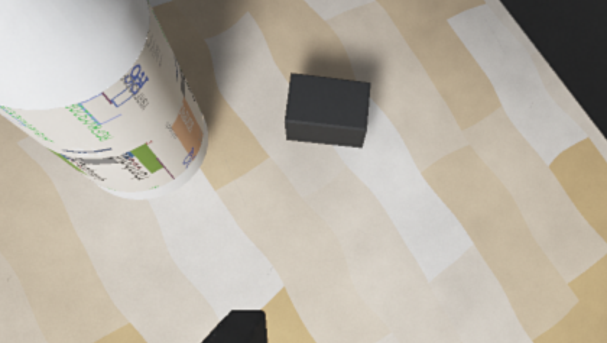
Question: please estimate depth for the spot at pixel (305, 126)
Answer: Looks like 29.7 cm.

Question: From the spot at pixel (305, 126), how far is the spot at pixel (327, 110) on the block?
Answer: They're about 1.4 cm apart.

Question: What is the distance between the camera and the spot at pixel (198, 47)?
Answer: Its depth is about 34 cm.

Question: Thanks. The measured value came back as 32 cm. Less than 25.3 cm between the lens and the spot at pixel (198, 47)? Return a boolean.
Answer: false

